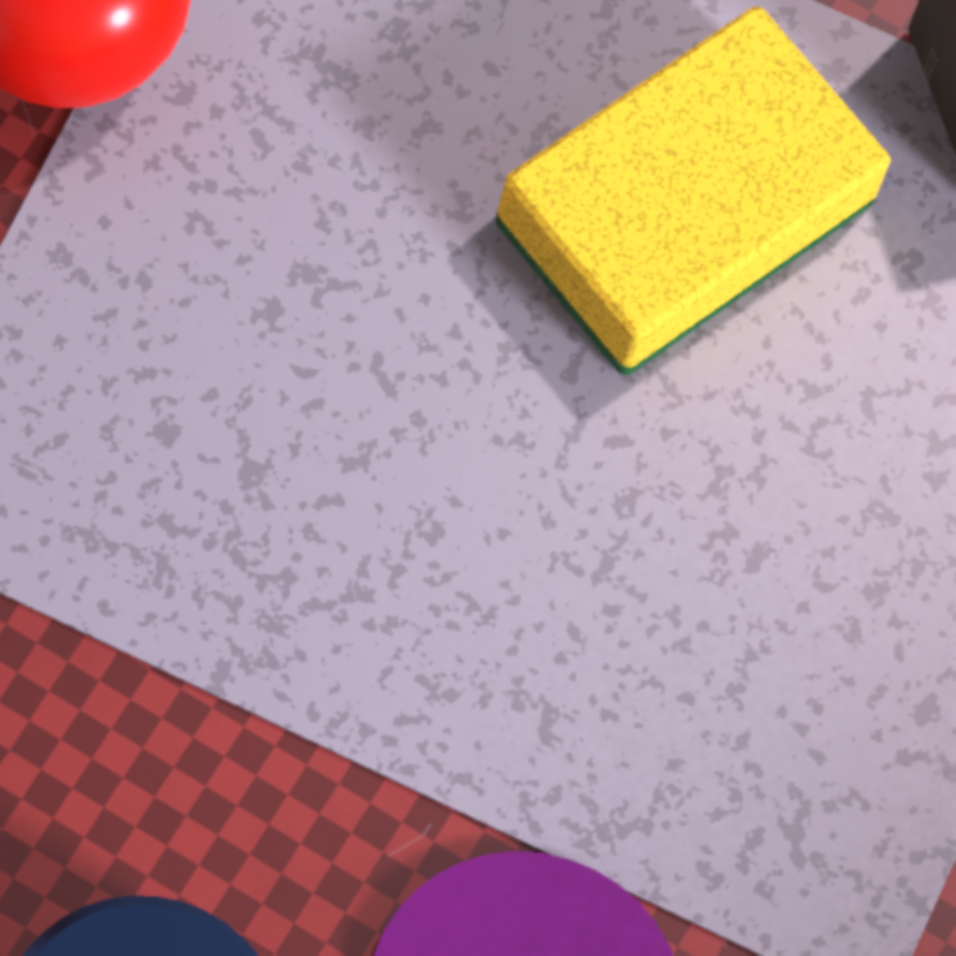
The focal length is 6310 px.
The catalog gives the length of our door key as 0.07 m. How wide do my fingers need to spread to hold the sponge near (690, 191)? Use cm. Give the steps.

Distance ~ 196.9 cm
Opposite edges: (625, 94), (758, 284)
Apparent size = sqrt((758 - 625)**2 + (284 - 94)**2) = 232 px
True size = distance * apparent size / focal length = 196.9 * 232 / 6310 = 7.2 cm
